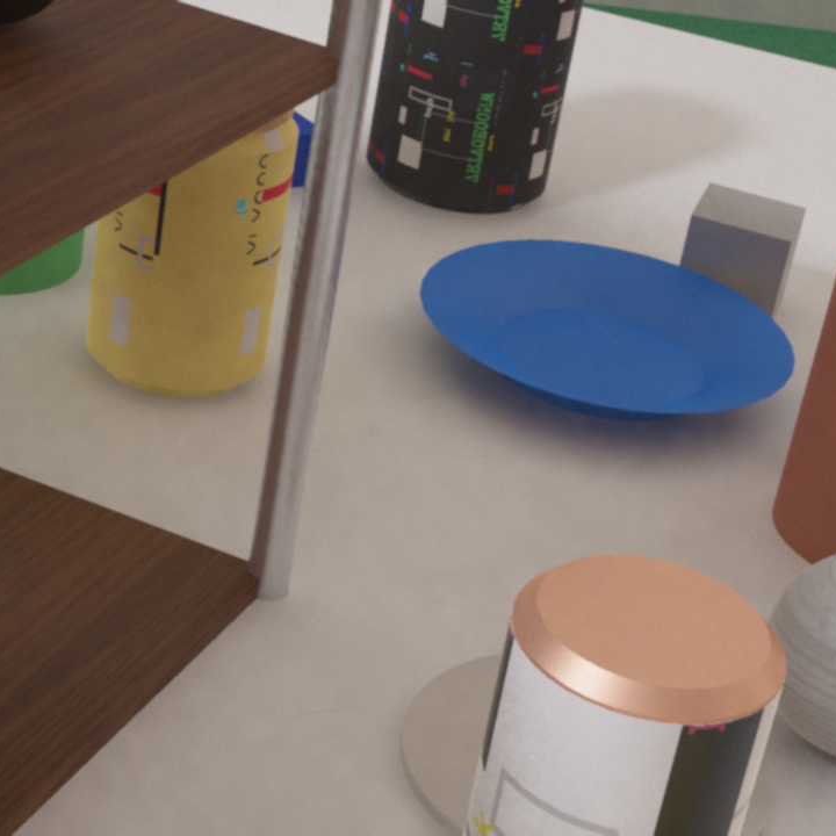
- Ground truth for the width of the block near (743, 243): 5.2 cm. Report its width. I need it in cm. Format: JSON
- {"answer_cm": 5.2}
